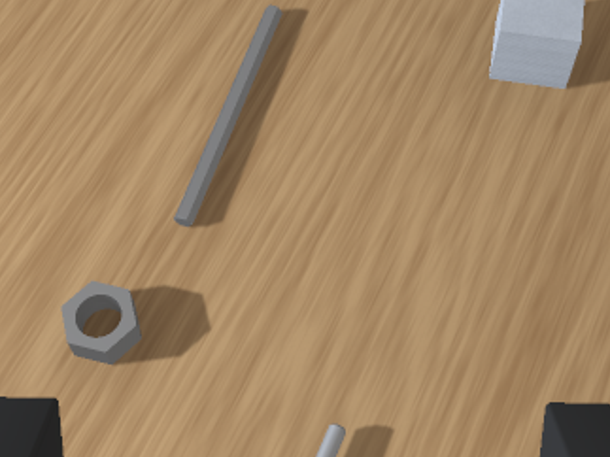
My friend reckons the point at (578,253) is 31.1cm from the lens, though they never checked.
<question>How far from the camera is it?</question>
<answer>25.4cm</answer>
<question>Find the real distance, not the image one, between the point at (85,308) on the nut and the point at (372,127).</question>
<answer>8.7cm</answer>
